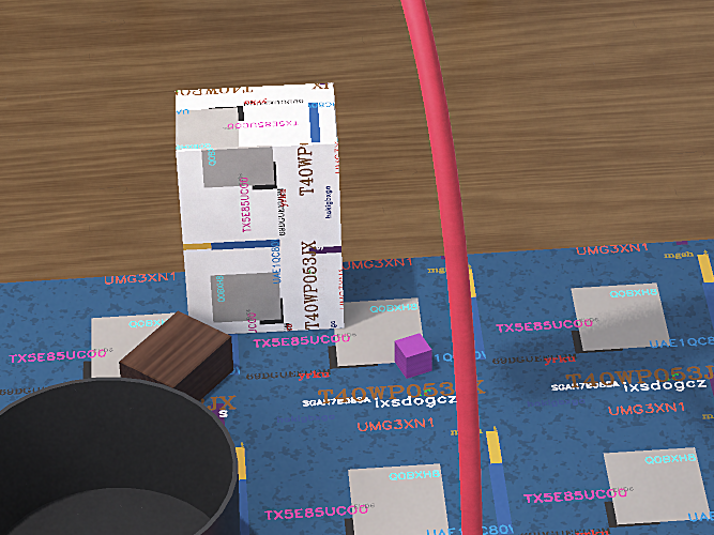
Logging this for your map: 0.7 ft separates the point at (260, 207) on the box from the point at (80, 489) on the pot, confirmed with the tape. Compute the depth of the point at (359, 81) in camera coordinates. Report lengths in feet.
10.4
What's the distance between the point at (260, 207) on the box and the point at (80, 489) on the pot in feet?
0.7
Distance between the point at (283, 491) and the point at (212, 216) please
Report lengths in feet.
0.6
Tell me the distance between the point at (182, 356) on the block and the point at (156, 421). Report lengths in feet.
0.3
